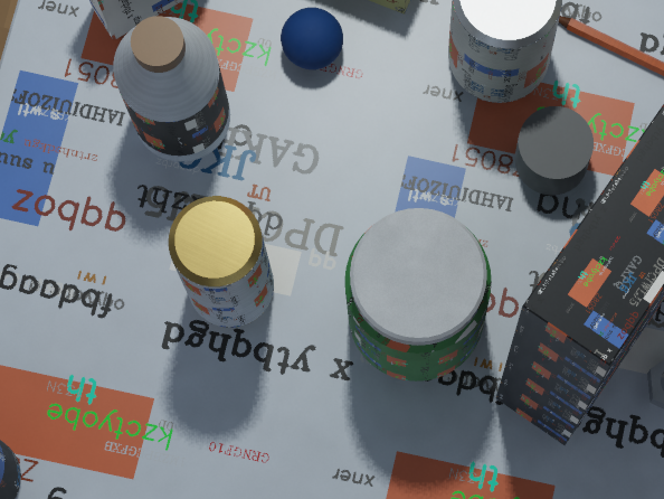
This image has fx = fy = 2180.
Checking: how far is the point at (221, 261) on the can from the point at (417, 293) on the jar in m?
Around 0.11m
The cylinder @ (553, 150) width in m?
Around 0.05m
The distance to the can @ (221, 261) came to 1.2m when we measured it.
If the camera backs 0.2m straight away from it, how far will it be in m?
1.4m
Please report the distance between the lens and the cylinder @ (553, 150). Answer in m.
Around 1.32m
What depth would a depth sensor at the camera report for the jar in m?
Around 1.21m
